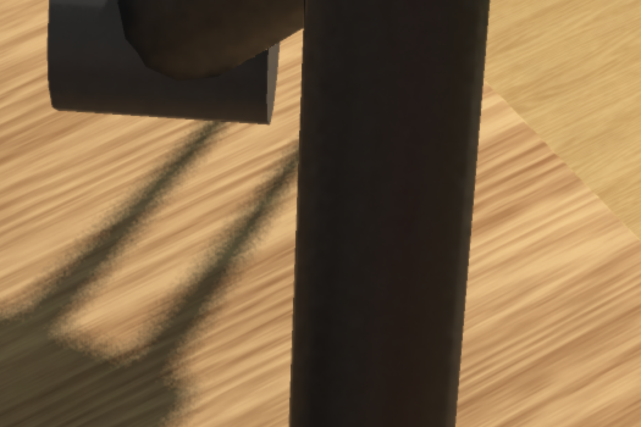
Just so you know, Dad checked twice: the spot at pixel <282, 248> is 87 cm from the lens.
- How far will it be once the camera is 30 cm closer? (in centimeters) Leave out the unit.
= 57
